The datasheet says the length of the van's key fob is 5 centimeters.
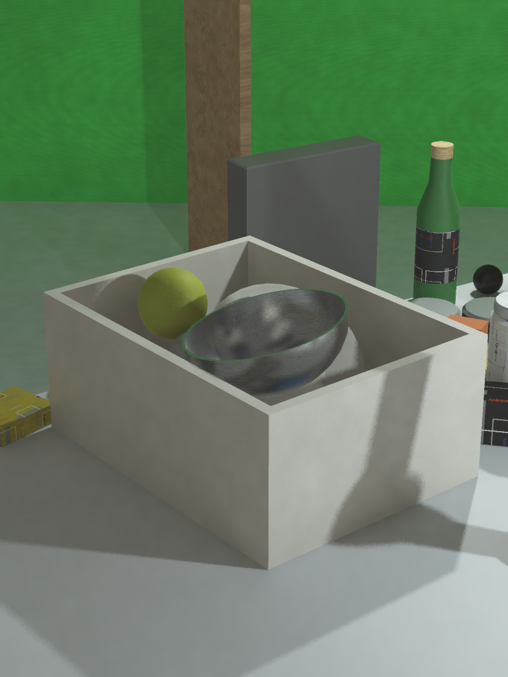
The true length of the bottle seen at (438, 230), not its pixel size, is 22 centimeters.
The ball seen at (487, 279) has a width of 4 centimeters.
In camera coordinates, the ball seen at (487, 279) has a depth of 209 centimeters.
